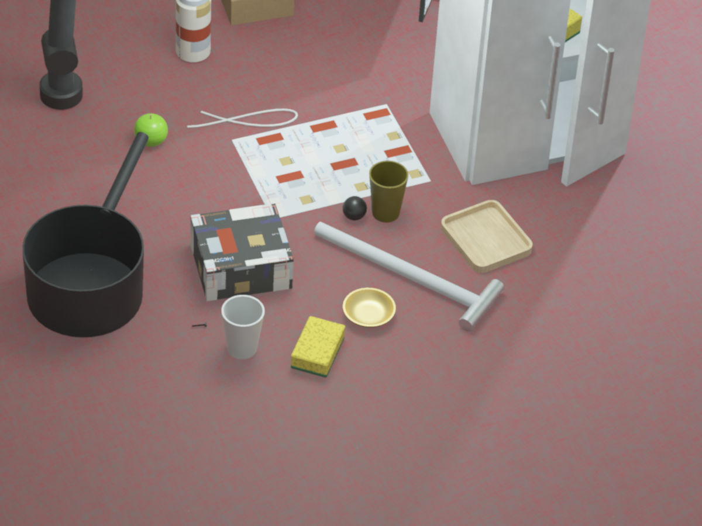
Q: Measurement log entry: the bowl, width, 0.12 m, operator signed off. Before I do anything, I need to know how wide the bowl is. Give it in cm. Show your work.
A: Actual span ≈ 12.0 cm (given)
So the width is 12.0 cm.
